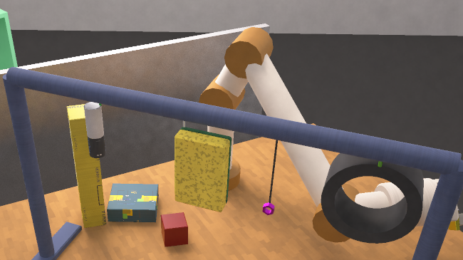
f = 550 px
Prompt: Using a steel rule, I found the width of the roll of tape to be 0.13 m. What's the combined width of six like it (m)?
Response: 0.78 m.

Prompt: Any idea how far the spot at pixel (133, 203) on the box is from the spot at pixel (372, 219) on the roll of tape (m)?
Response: 0.551 m.

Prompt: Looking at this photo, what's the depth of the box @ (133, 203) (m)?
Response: 1.19 m.

